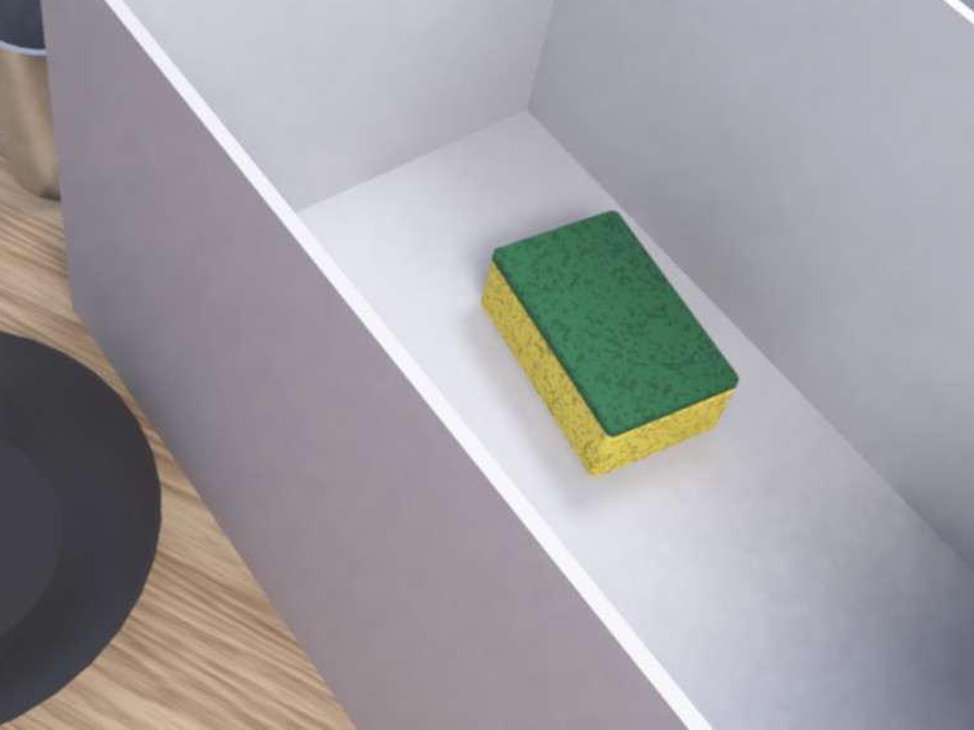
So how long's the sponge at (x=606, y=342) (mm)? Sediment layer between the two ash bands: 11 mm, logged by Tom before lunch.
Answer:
The span of the sponge at (x=606, y=342) along its longest direction is 109 mm.
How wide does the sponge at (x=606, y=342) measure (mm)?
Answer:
The sponge at (x=606, y=342) has a width of 75 mm.
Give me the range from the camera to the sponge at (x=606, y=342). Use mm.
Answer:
The range from the camera to the sponge at (x=606, y=342) is 618 mm.
